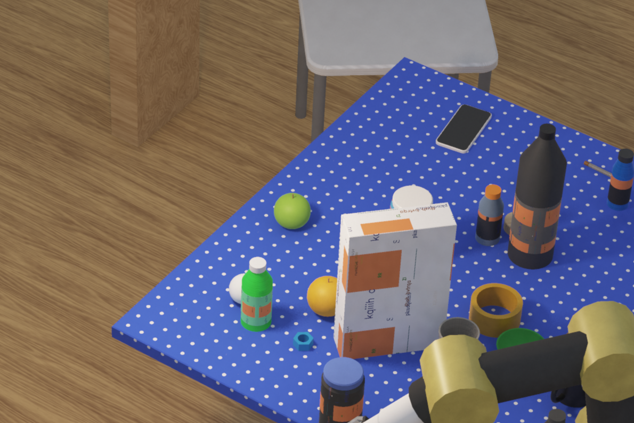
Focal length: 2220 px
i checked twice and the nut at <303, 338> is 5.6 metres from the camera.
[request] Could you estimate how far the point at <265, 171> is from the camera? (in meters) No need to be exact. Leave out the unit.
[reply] 7.5
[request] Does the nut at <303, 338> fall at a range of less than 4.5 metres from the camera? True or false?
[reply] False
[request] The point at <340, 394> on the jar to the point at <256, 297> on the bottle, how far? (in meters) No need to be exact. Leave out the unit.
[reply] 0.4
